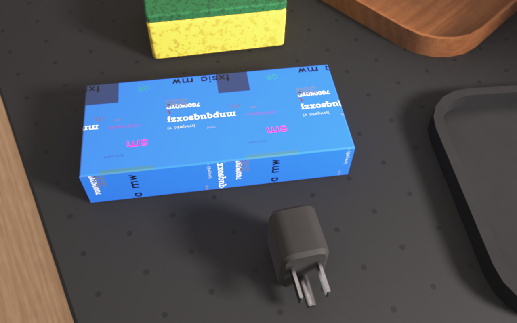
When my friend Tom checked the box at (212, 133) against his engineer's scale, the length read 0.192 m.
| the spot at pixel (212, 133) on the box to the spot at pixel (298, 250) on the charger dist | 0.115 m. |
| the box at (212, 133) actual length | 0.192 m. |
